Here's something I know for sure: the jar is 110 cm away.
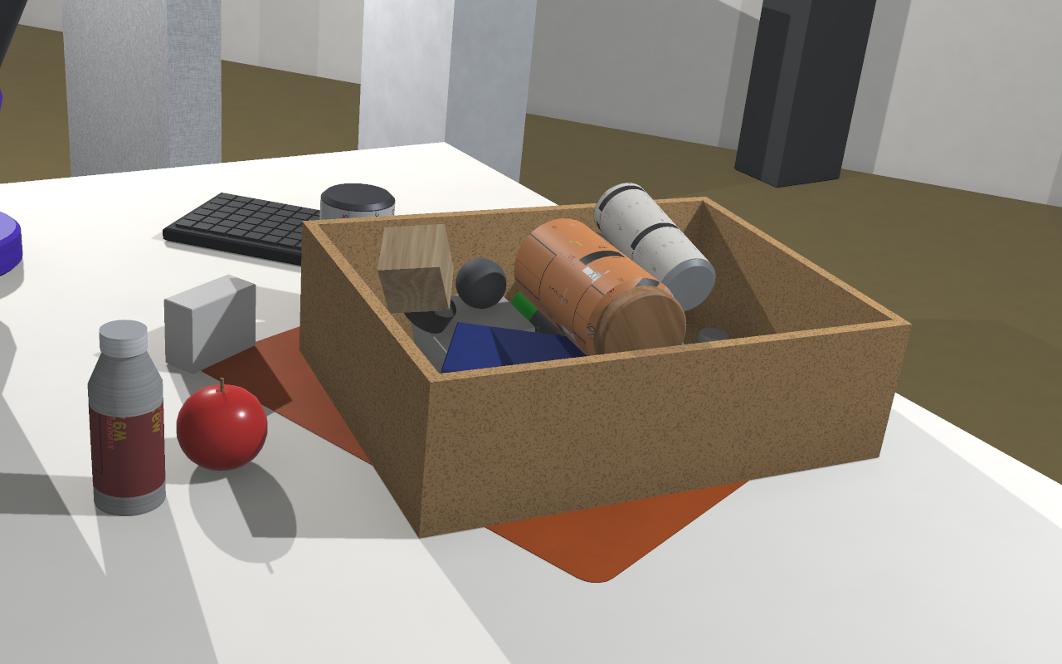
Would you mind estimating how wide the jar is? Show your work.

Distance = 110.0 cm (from the question)
Endpoints: (568, 338), (629, 258)
Size in the image = sqrt((629 - 568)^2 + (338 - 258)^2) = 101 px
Focal length ≈ 1260 px
Real size = distance * size in the image / focal length = 110.0 * 101 / 1260 = 8.8 cm
